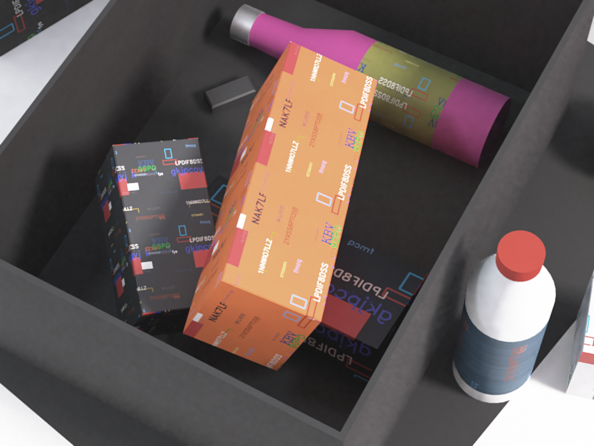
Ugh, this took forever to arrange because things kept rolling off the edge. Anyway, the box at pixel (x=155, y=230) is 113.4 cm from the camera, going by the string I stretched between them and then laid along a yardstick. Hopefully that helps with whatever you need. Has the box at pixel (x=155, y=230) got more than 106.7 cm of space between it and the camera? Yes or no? Yes
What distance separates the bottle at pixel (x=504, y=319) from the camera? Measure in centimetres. 109.6
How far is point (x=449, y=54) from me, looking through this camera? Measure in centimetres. 140
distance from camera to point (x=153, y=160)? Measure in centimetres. 115.2
